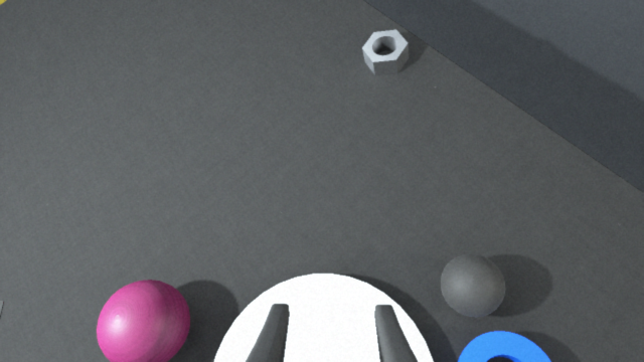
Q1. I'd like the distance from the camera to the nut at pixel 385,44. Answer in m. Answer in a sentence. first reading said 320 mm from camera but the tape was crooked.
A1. The z-distance from the camera to the nut at pixel 385,44 is 0.426 metres.

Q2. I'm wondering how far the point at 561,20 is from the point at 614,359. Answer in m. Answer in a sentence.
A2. In the real scene, the point at 614,359 and the point at 561,20 are separated by 0.463 metres, point to point.

